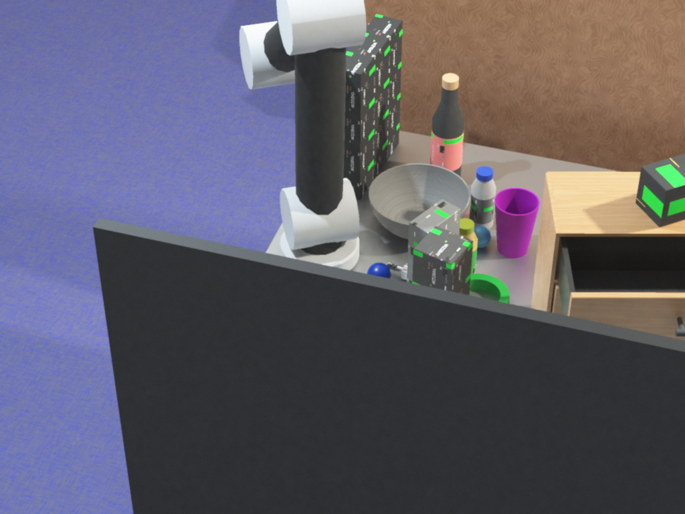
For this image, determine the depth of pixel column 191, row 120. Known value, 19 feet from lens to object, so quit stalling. 19 feet, as you mentioned.
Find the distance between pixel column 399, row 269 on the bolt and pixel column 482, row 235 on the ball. It comes to 0.7 feet.
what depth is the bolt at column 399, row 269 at Depth: 11.2 feet.
